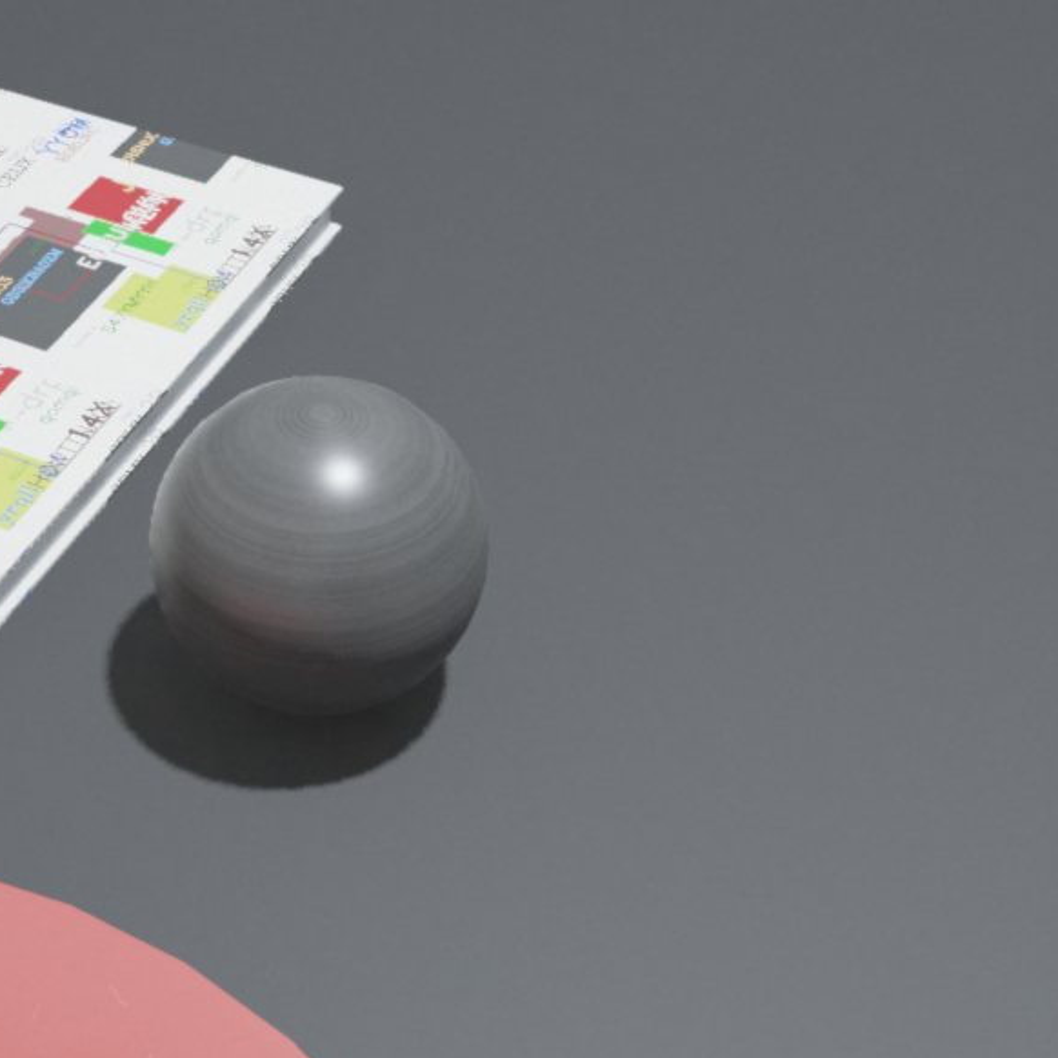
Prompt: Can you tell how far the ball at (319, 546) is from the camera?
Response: 14 inches

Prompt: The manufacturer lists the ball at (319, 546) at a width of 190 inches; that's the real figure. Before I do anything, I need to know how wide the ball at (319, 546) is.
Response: I think there's been a mix-up: it looks like 2 inches, not 190 inches.

